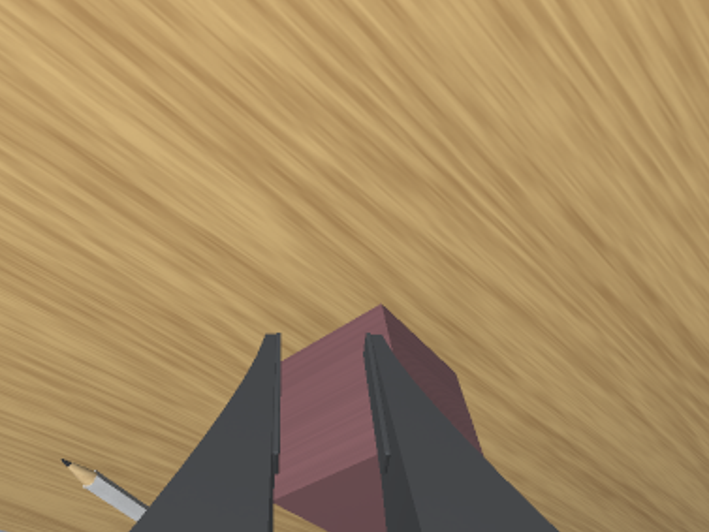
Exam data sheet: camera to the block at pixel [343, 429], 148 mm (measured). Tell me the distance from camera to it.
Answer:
148 mm
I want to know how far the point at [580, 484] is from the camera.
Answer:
~262 mm
